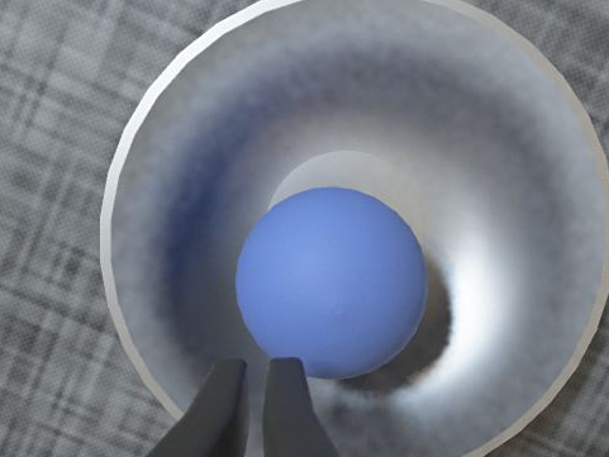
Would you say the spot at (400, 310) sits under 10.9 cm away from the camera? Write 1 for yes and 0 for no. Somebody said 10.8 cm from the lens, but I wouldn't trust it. 0
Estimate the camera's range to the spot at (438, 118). 18 cm
